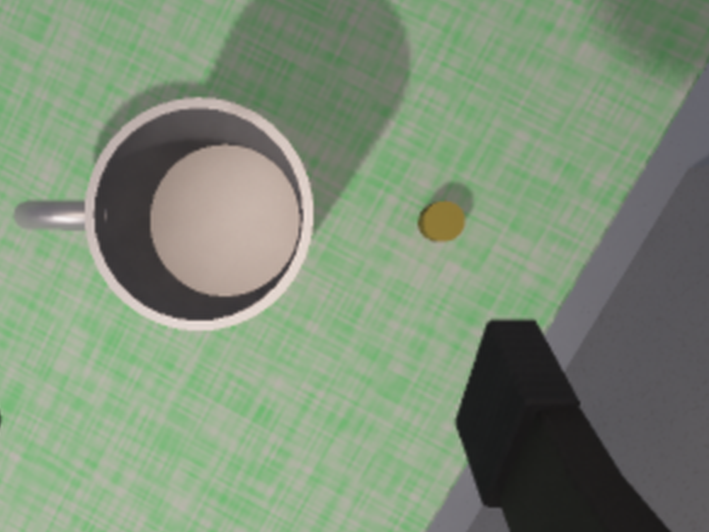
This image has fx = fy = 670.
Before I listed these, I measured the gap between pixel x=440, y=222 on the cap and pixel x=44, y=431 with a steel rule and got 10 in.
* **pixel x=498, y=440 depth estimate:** 5 in
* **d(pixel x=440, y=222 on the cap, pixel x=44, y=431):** 10 in
